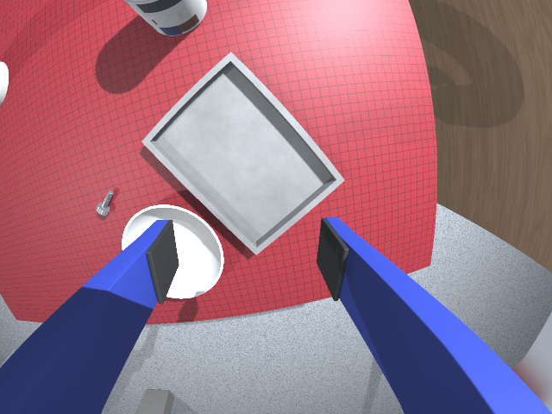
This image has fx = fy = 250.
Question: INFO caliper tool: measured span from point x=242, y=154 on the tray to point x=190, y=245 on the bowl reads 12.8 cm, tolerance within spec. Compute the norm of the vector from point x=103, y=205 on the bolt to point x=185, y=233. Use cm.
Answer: 11.1 cm

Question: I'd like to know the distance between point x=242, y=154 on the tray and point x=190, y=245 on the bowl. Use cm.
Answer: 12.8 cm

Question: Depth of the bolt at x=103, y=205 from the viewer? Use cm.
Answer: 25.6 cm

